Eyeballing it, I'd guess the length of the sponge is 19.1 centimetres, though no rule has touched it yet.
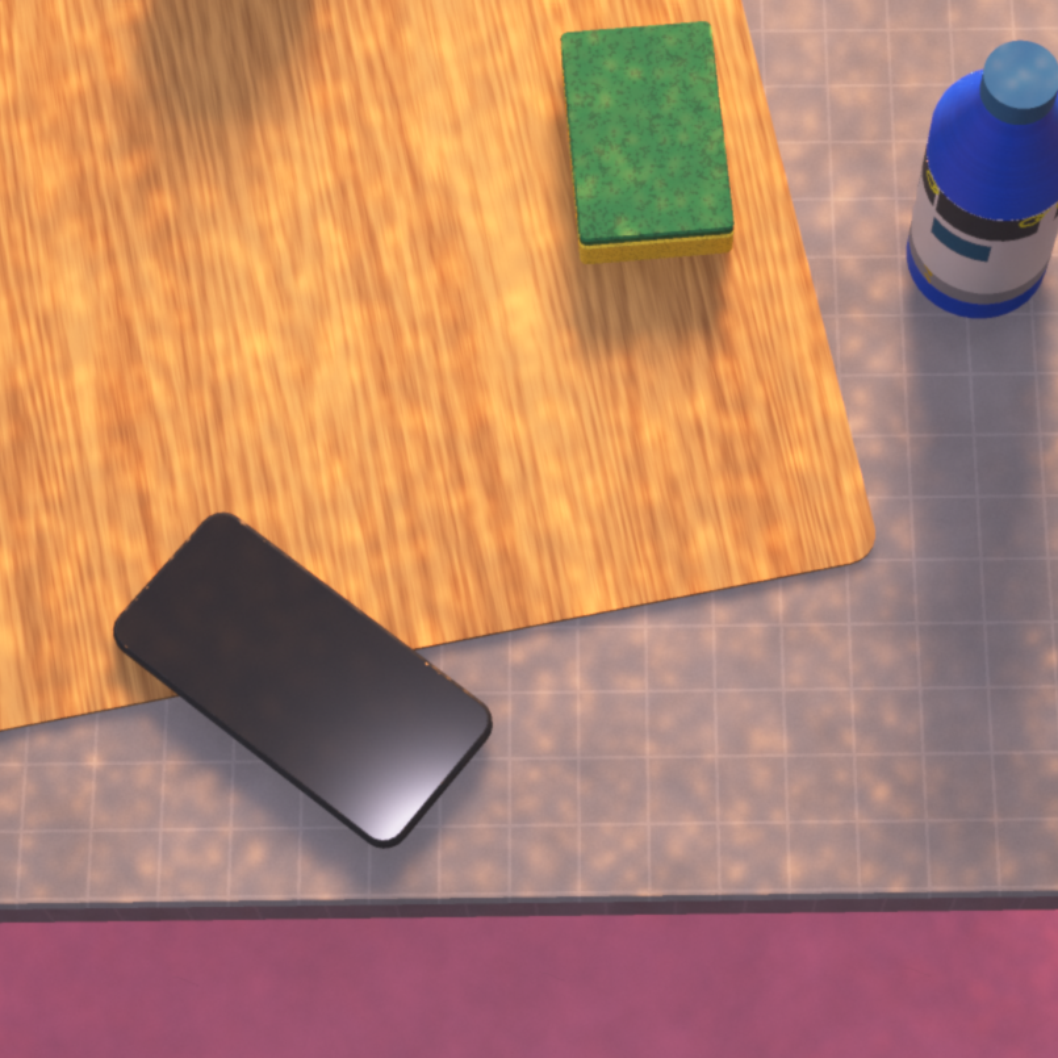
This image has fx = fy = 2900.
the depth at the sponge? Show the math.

Real span ≈ 10.6 cm
Endpoints: (636, 26), (658, 258)
Apparent span = √((658 − 636)² + (258 − 26)²) = 233 px
Depth = focal length × real span ÷ apparent span = 2900 × 10.6 ÷ 233 = 131.9 cm
